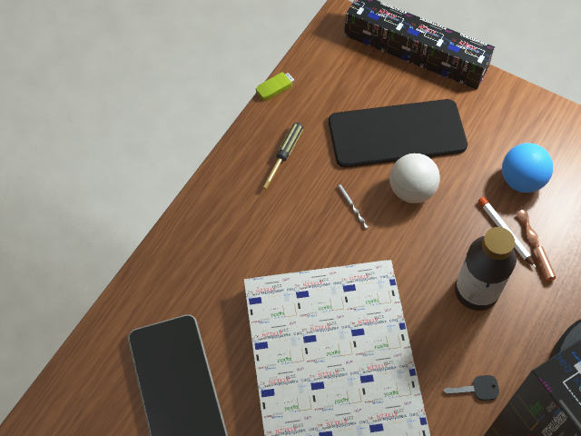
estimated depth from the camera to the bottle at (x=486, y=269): 874 millimetres.
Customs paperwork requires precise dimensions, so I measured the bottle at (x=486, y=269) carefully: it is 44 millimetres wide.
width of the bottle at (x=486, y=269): 44 millimetres.
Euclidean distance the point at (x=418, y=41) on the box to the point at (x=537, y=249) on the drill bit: 284 millimetres.
